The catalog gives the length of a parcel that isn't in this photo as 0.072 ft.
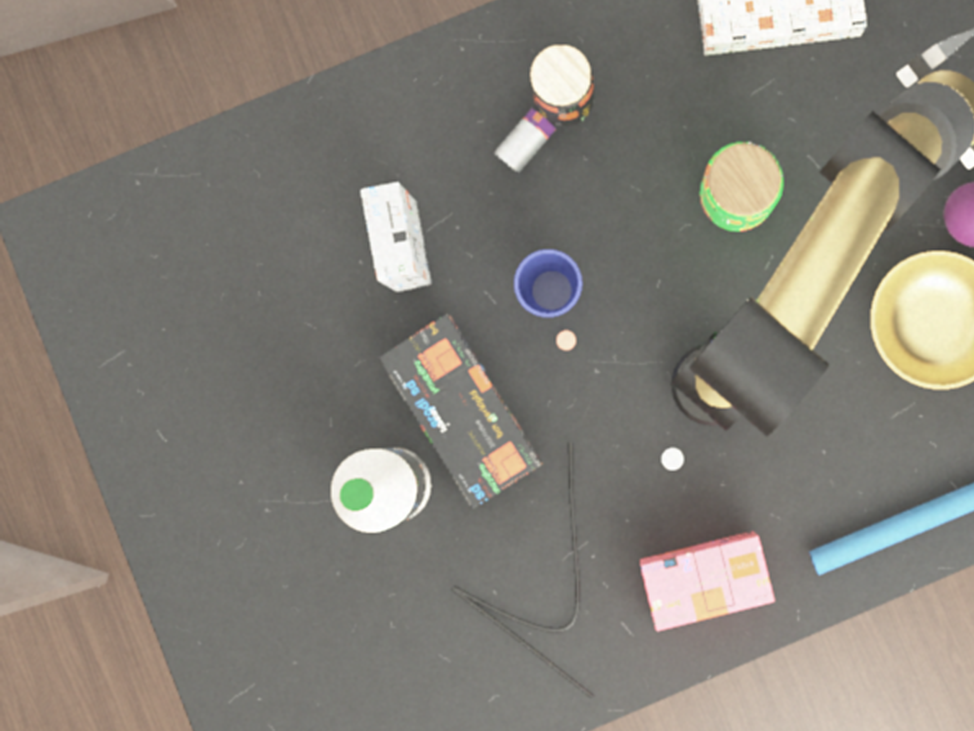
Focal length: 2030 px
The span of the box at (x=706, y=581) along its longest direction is 0.4 ft.
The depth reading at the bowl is 7 ft.
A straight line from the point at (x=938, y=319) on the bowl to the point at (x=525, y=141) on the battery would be 1.5 ft long.
